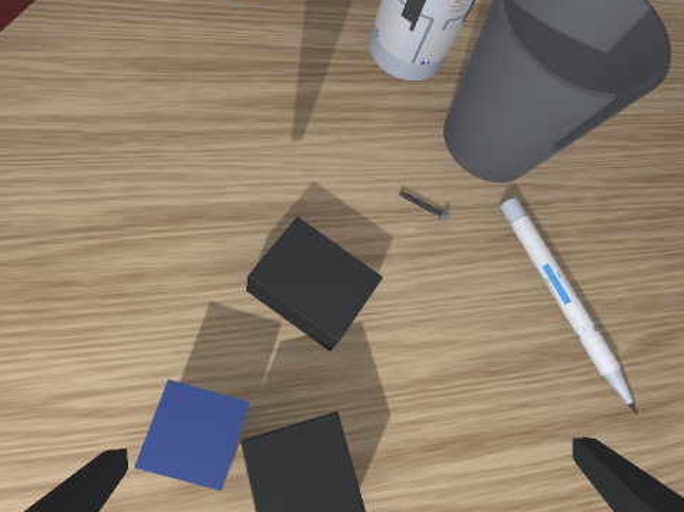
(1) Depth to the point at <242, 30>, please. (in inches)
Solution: approx. 12.3 in
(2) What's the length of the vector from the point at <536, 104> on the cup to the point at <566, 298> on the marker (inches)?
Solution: approx. 4.3 in
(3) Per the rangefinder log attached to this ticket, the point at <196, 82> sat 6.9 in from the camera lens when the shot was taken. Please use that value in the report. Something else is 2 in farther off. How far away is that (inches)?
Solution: 8.9 in
